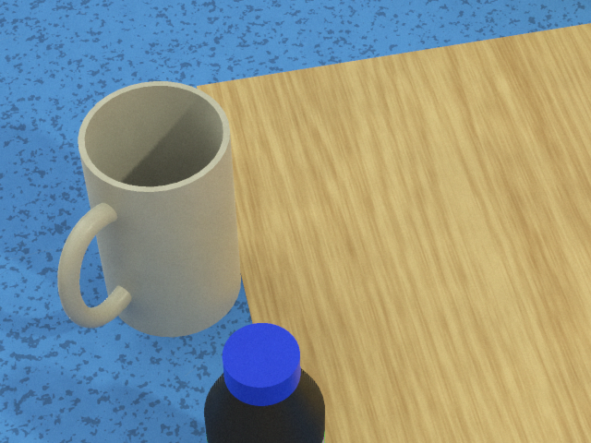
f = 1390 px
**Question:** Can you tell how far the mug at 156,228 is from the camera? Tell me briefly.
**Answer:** The depth is 63.4 centimeters.

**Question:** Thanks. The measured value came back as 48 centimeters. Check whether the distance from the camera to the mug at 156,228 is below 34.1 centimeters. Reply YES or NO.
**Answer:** NO

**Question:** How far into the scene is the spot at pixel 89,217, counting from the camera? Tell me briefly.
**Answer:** That's 47.3 centimeters.

